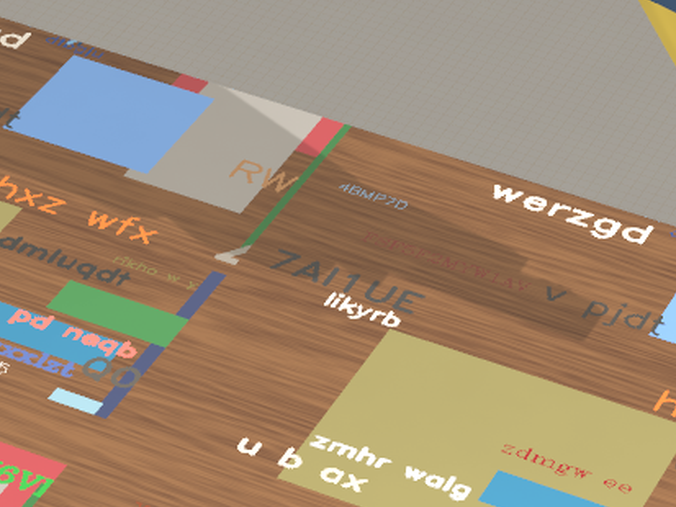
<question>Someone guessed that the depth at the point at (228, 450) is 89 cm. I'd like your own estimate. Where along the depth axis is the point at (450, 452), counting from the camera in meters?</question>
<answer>1.186 m</answer>
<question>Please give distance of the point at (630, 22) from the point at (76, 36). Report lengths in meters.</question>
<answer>0.455 m</answer>
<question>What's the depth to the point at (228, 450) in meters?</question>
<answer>1.178 m</answer>
